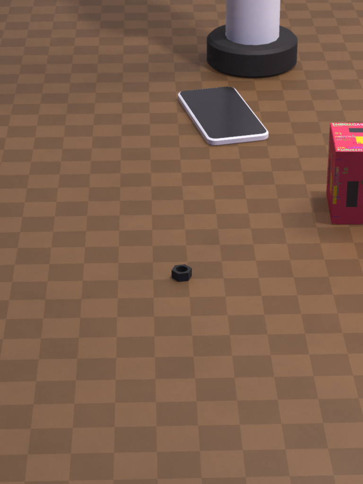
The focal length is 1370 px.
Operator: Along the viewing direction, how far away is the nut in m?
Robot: 1.22 m
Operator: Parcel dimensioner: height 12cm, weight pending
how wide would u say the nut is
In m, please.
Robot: 0.02 m
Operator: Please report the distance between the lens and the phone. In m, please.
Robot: 1.53 m
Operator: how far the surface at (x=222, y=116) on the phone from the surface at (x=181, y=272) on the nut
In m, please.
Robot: 0.35 m
